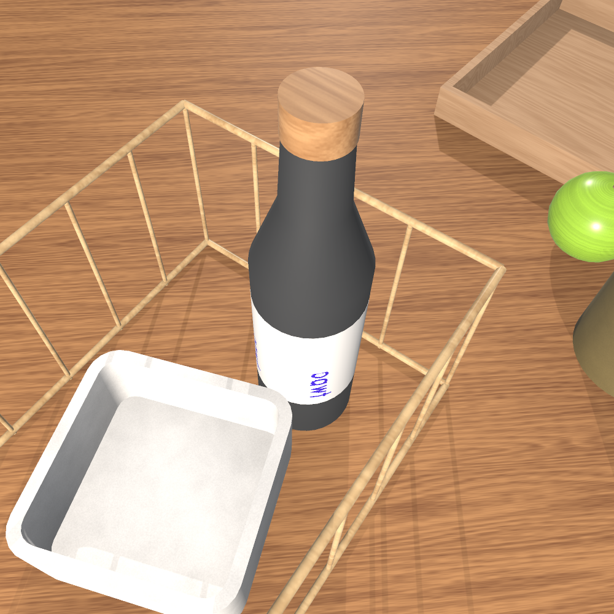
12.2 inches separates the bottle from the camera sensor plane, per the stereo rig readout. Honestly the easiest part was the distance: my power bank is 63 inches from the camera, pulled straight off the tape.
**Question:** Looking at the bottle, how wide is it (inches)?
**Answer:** 2.6 inches.

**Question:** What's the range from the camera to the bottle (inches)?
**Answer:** 12.2 inches.

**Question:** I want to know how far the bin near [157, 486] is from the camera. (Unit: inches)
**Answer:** 17.4 inches.

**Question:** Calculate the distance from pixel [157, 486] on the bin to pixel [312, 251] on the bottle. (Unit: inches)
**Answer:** 9.1 inches.

